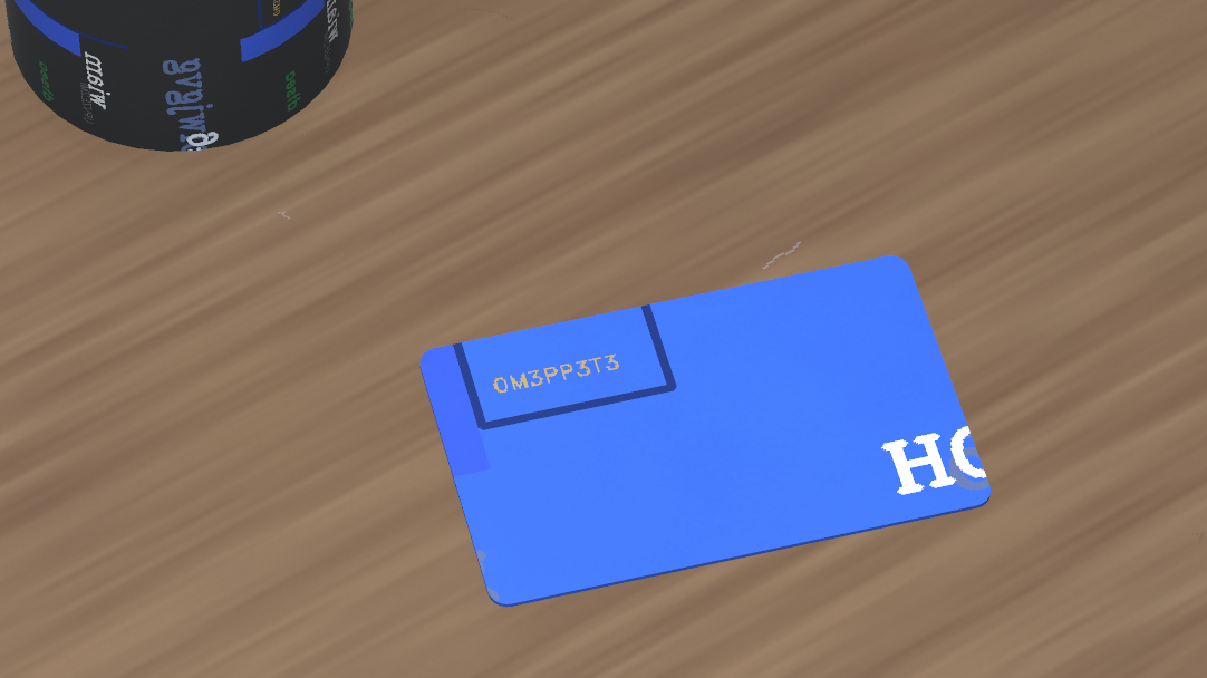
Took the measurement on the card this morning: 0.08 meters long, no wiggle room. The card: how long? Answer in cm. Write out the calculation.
True size: about 8.0 cm (from the question)
So the length is 8.0 cm.
